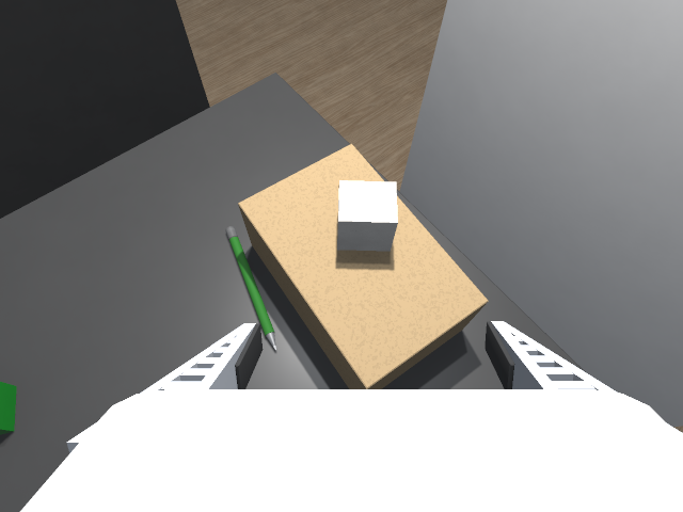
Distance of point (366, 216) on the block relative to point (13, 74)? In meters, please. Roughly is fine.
Somewhere around 0.62 m.

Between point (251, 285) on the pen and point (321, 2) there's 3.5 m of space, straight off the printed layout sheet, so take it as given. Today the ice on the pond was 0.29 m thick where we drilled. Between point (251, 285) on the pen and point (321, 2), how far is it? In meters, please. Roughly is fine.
Straight line: 3.5 m.

